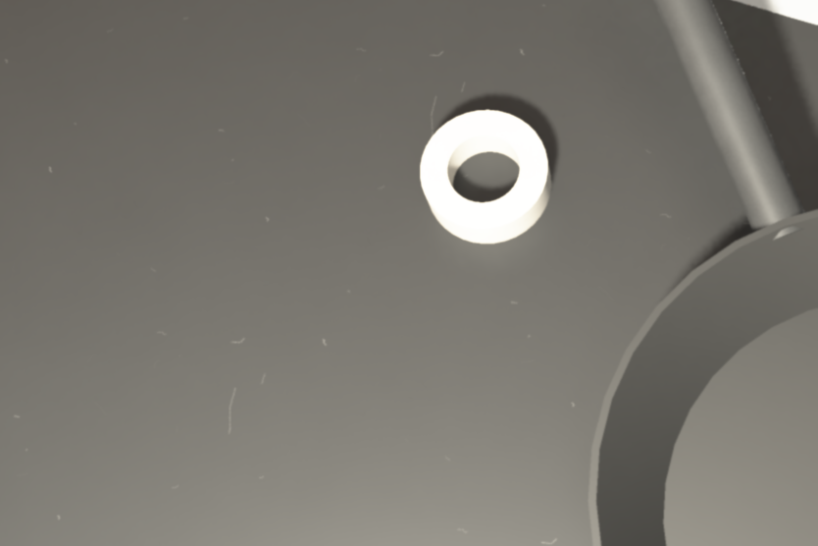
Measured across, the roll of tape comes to 2.1 in.
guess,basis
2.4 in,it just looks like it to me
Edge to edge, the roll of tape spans 2.1 in.
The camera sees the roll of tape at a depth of 32.6 in.
